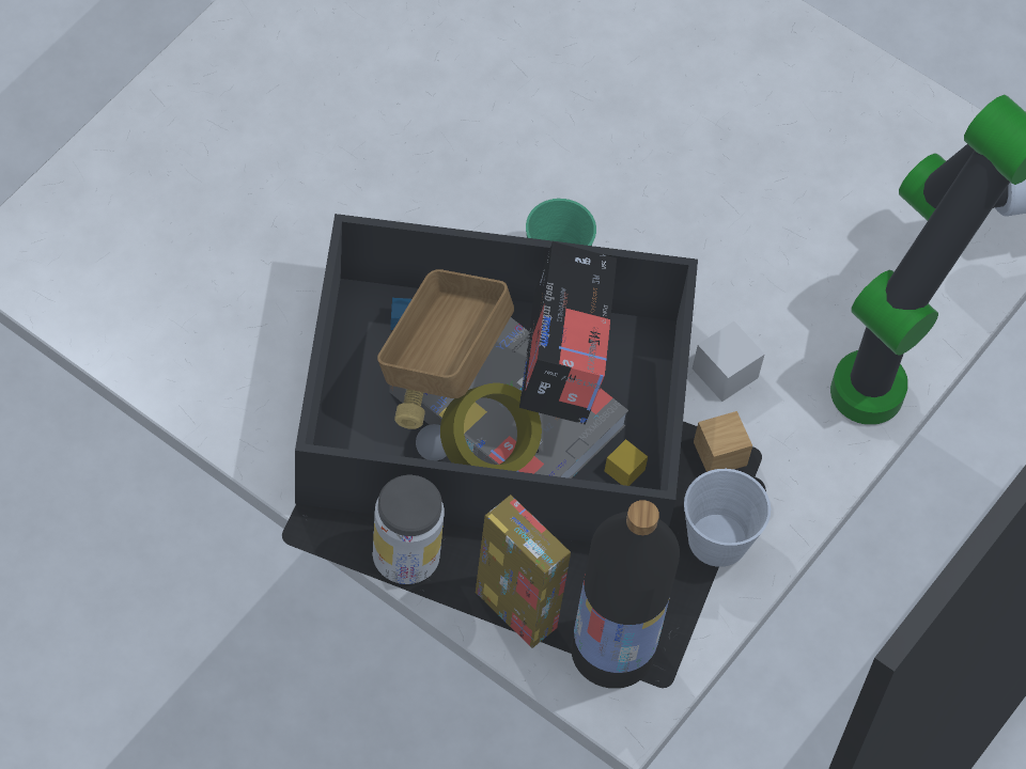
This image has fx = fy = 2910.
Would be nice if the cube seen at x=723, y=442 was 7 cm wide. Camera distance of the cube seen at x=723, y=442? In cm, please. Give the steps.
Physical size ≈ 5.5 cm
Opposite edges: (698, 450), (747, 436)
Size in pixels = √((747 − 698)² + (450 − 436)²) = 51 px
Distance from the camera = focal length × physical size / size in pixels = 2910 × 5.5 / 51 = 313.8 cm
